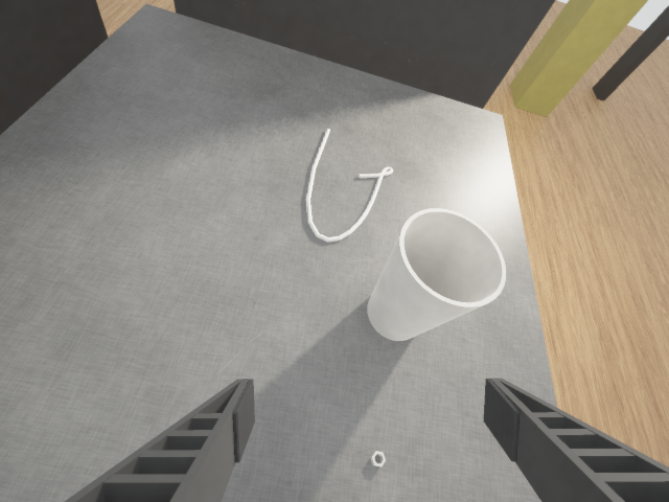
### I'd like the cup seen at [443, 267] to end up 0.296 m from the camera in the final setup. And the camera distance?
It's about 0.294 m away.

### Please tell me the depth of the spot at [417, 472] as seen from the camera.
0.263 m or so.

